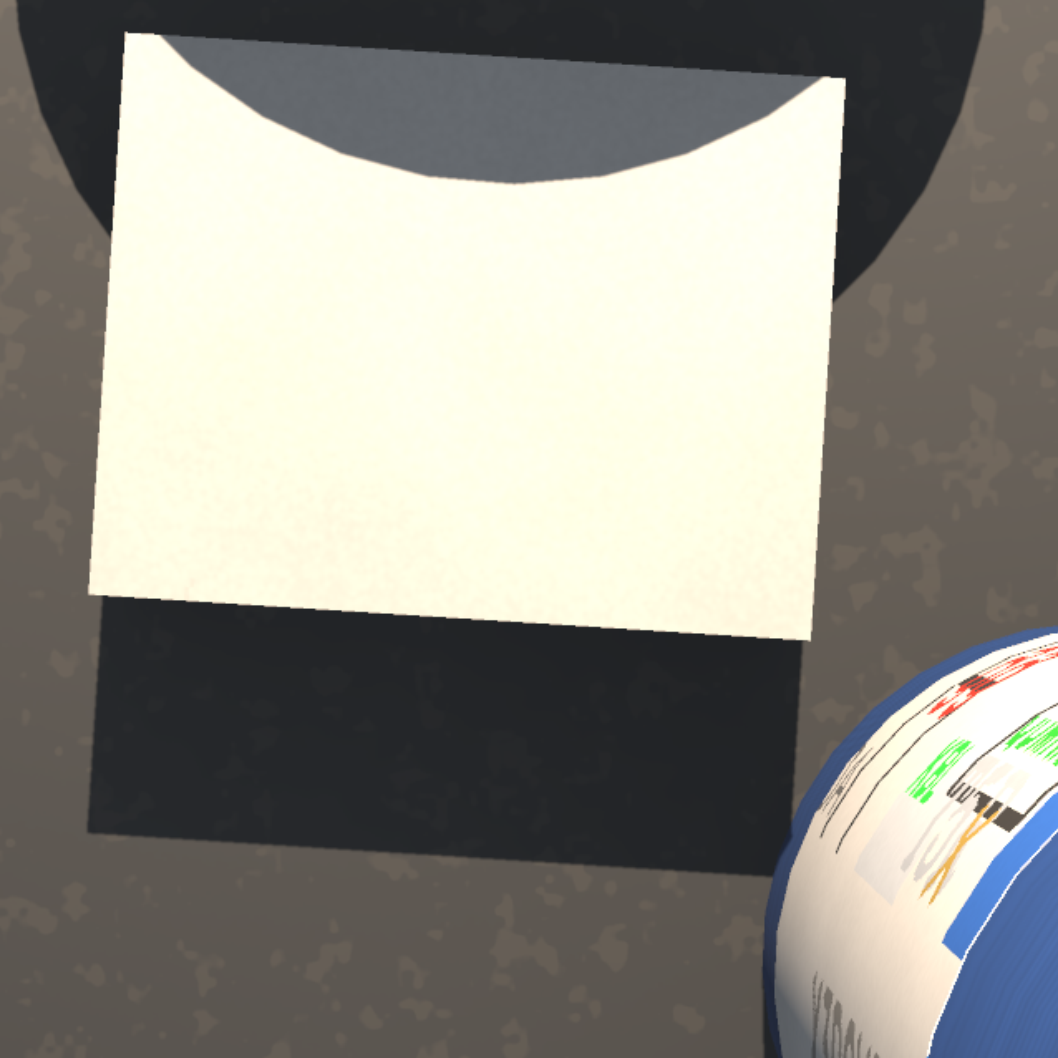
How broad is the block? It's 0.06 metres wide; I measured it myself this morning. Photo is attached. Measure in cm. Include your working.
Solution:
True size ~ 6.0 cm (as stated)
No estimate is needed, so the answer is 6.0 cm.
